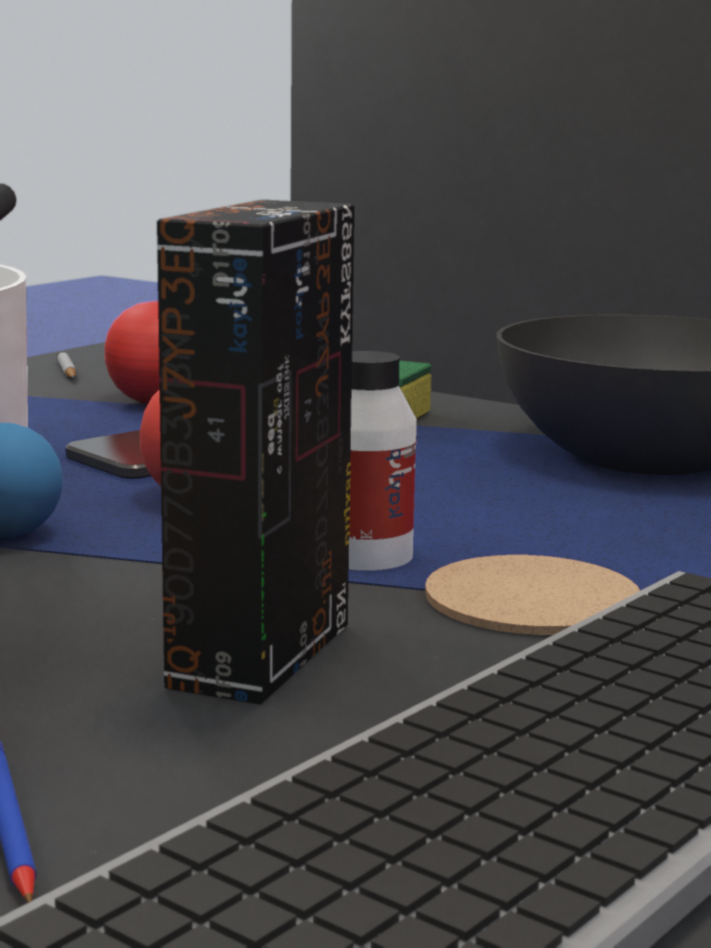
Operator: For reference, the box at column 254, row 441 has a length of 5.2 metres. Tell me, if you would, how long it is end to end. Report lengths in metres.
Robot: It looks closer to 0.193 metres, so I'd double-check that 5.2 metres.
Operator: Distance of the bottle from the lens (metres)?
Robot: 0.715 metres
